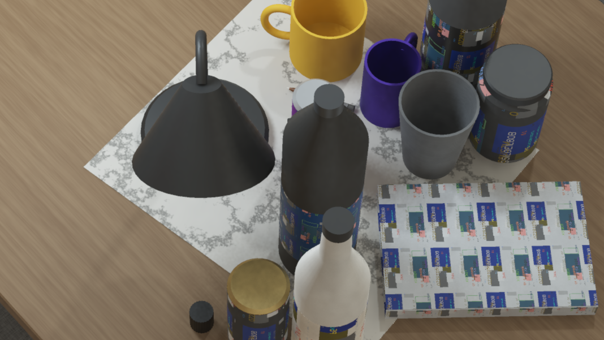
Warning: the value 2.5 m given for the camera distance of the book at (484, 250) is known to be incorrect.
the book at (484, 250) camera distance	1.89 m.
